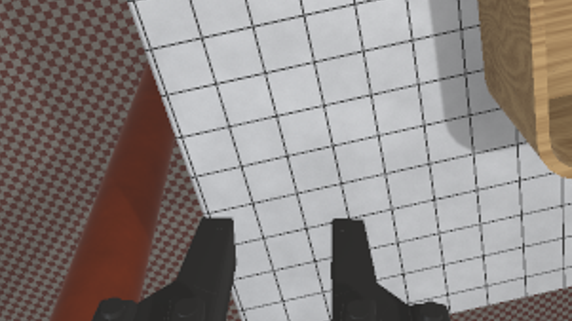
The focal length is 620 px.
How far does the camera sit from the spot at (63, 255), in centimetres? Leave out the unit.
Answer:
157
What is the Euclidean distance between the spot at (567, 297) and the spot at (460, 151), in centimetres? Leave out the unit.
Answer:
151
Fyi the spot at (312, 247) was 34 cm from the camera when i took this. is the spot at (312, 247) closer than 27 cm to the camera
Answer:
no
